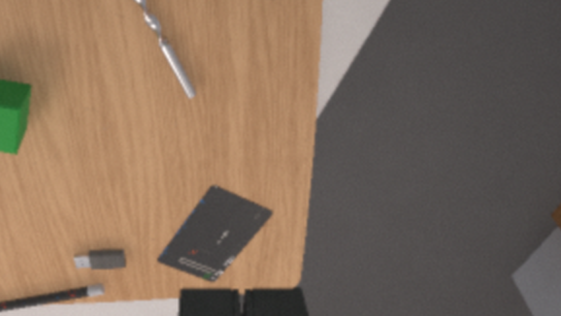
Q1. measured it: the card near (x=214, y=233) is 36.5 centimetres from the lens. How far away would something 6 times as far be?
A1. That comes to 219 centimetres.

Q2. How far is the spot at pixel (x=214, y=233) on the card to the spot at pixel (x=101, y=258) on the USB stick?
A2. 8 centimetres

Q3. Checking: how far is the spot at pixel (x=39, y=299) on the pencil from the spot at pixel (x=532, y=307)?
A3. I get 158.3 centimetres.

